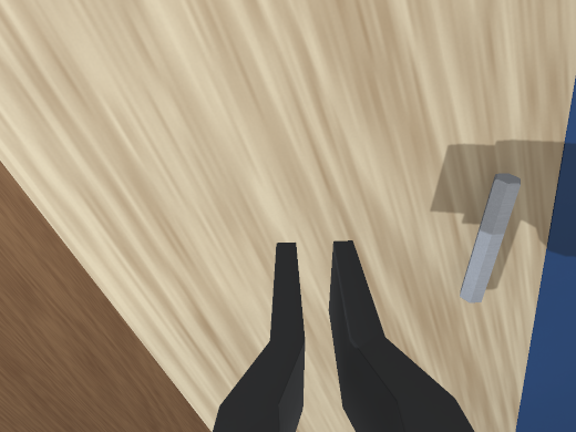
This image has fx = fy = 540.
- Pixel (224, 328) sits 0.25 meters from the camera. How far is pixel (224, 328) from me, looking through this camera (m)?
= 0.25
